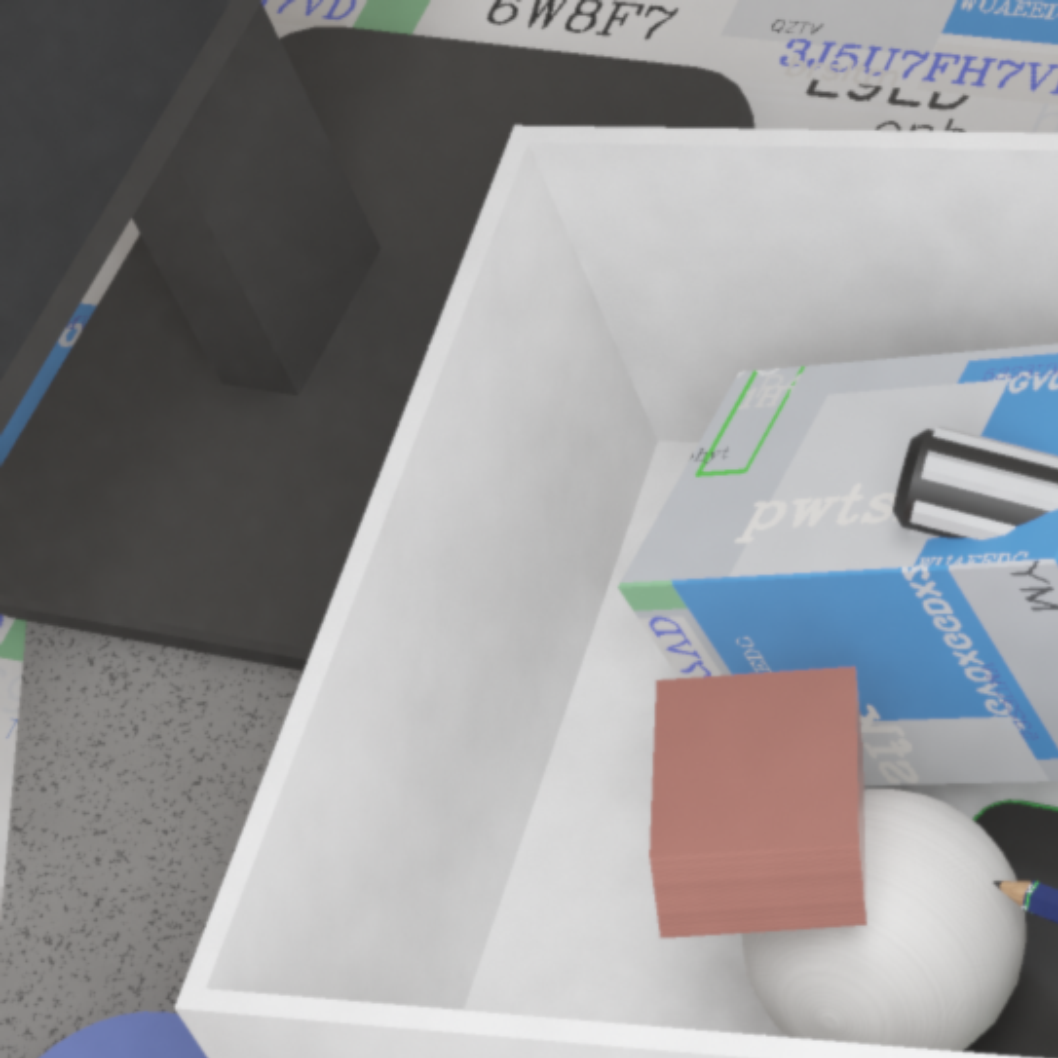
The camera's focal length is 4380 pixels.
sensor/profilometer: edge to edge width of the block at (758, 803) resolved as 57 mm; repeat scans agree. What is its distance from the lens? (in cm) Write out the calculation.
Real span ≈ 5.7 cm, as given
Opposite edges: (652, 809), (864, 795)
Span in pixels = √((864 - 652)² + (809 - 795)²) = 212 px
Depth = focal length × real span / span in pixels = 4380 × 5.7 / 212 = 117.8 cm
